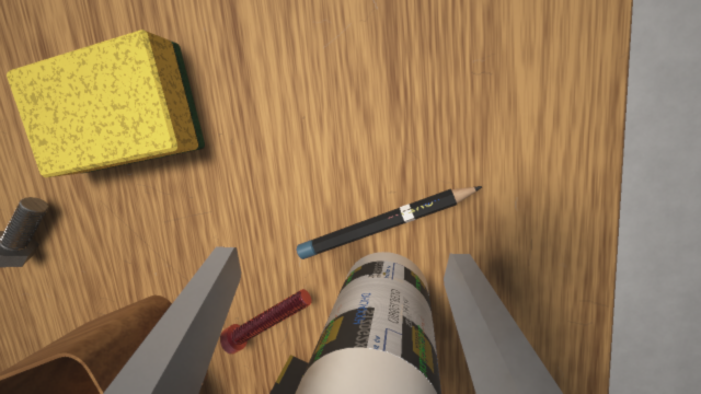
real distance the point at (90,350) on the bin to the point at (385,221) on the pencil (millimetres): 187
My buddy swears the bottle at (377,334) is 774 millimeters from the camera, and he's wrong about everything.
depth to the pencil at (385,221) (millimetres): 189
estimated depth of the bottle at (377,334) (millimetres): 119
